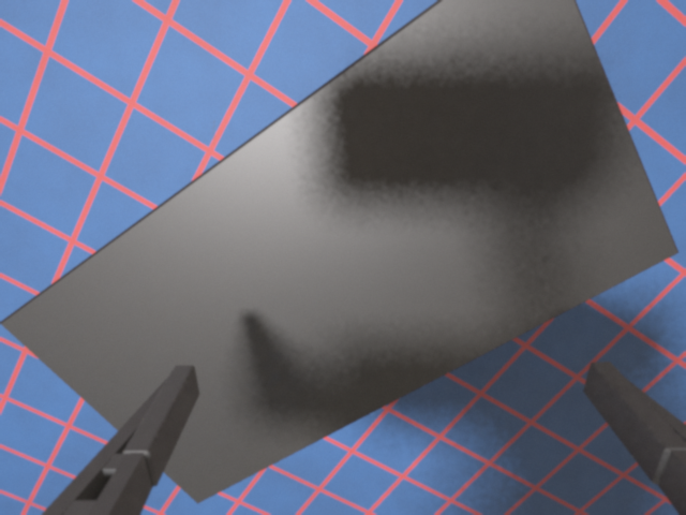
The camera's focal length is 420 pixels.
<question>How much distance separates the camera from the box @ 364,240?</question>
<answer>It's 132 mm away.</answer>
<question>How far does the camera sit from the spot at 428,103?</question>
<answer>Its depth is about 117 mm.</answer>
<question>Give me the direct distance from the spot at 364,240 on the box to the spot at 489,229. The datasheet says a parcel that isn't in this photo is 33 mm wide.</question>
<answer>About 39 mm.</answer>
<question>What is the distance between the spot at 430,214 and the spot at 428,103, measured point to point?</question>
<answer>Roughly 32 mm.</answer>
